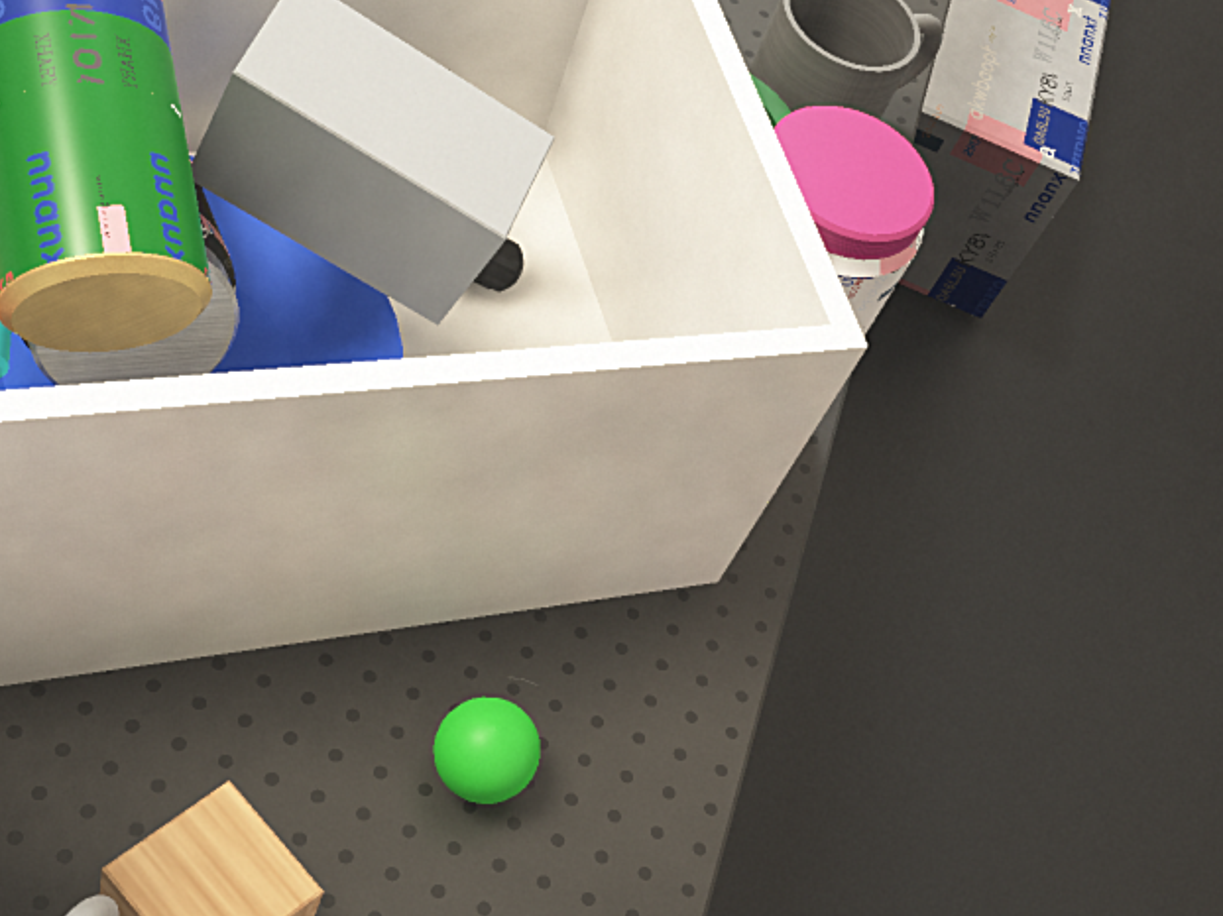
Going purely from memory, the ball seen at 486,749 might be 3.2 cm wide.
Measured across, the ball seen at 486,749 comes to 3.8 cm.
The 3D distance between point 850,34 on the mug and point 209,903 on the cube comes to 56.5 cm.
